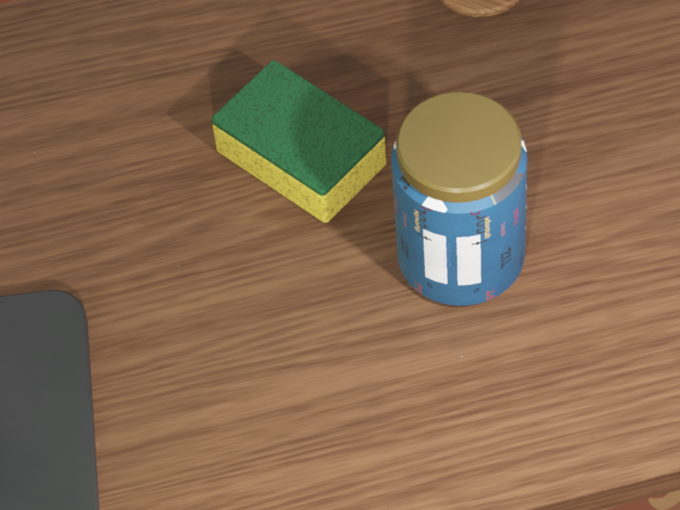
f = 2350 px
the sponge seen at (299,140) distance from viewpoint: 1.64 meters
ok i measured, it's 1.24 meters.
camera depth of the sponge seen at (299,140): 1.24 meters
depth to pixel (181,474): 1.17 meters
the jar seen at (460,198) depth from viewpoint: 1.13 meters
